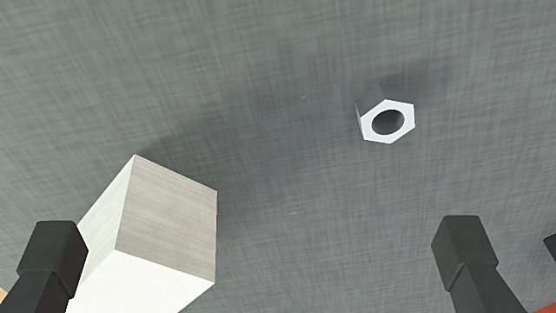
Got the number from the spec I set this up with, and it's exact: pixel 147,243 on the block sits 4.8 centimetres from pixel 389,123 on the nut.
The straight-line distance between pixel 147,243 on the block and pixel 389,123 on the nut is 4.8 centimetres.
